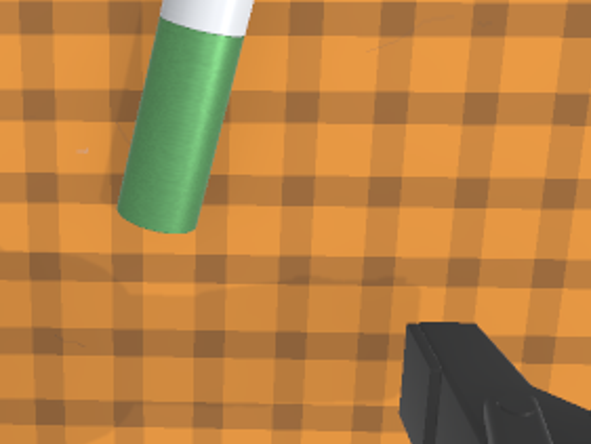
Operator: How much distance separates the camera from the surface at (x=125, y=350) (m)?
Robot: I'd estimate 0.177 m.
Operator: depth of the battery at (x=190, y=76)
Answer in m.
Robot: Close to 0.146 m.
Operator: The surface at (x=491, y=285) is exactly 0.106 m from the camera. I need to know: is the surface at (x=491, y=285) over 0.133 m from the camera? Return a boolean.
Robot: false
